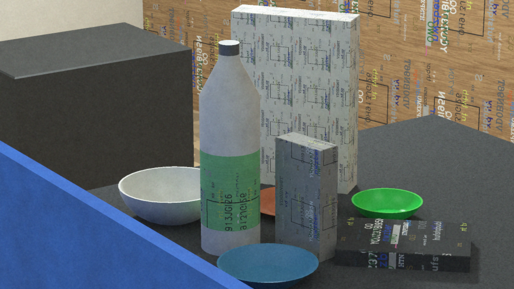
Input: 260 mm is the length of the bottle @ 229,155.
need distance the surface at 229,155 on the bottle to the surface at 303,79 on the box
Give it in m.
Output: 0.27
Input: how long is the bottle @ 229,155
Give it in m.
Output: 0.26
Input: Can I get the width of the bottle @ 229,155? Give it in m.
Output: 0.07
